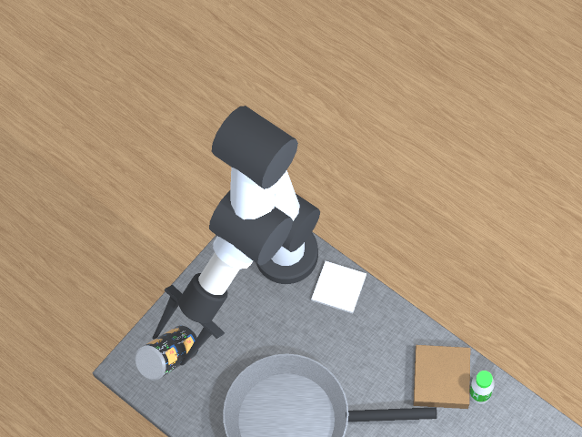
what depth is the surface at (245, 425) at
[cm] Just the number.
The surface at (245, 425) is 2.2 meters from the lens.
220

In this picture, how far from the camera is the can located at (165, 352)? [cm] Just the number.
204

